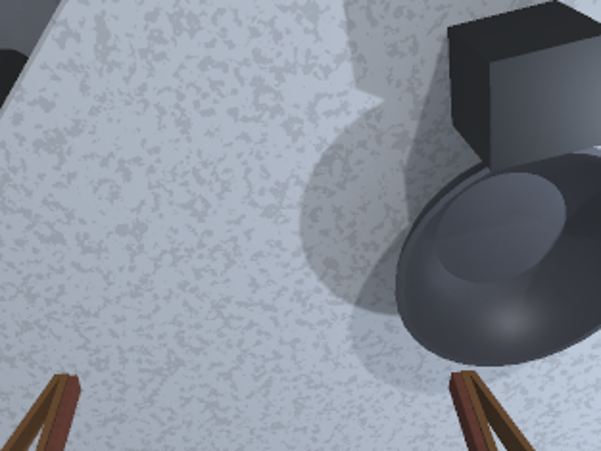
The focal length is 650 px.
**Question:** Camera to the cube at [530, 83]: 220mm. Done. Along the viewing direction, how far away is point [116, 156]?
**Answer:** That's 253mm.

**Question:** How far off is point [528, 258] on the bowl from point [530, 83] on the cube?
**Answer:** Straight line: 112mm.

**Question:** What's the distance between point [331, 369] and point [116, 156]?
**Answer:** I get 158mm.

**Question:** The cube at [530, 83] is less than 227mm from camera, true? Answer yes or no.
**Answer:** yes

